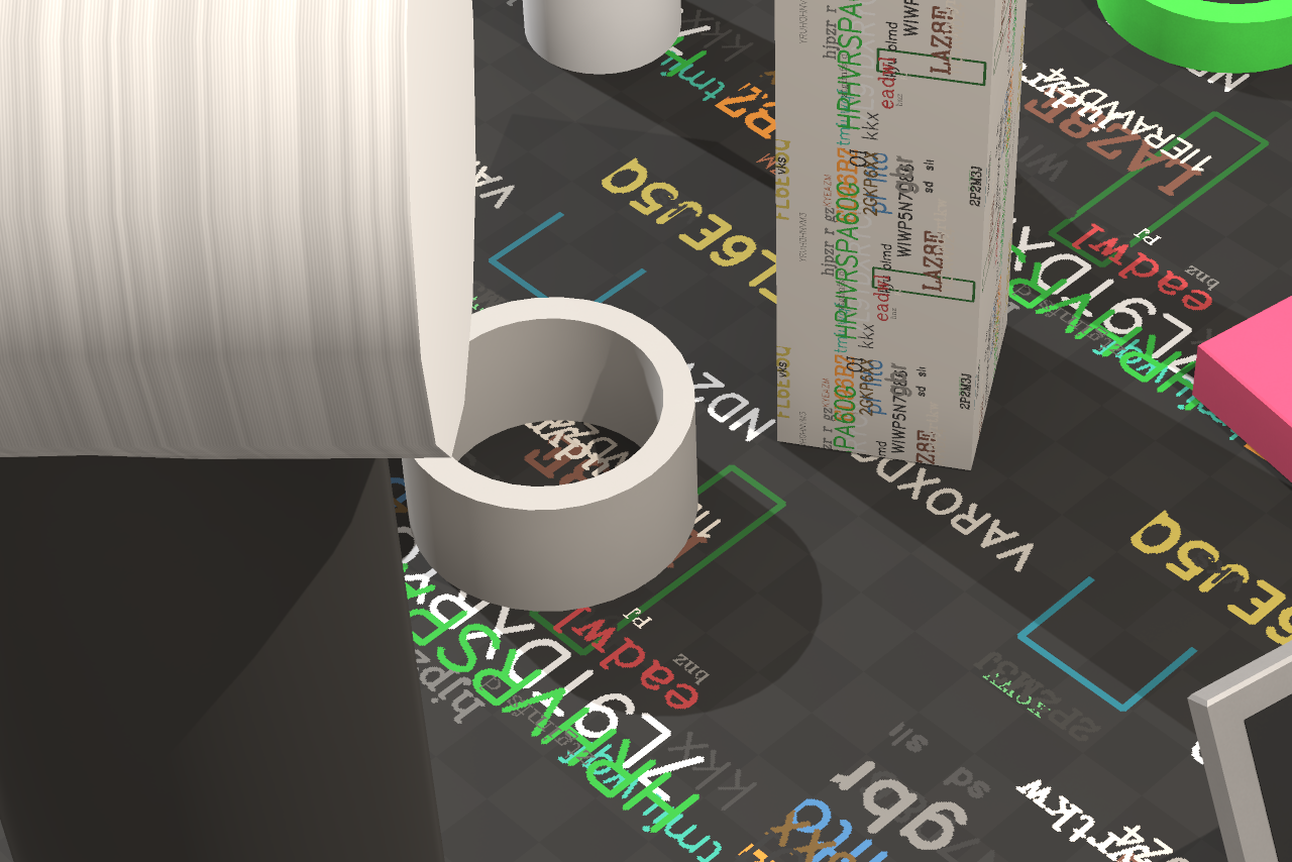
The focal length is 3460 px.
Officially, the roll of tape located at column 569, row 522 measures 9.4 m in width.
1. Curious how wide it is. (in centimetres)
About 9.4 cm, going by the photo. Is 9.4 m a typo?
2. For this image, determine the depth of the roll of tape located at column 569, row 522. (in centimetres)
I'd say 108.5 cm.
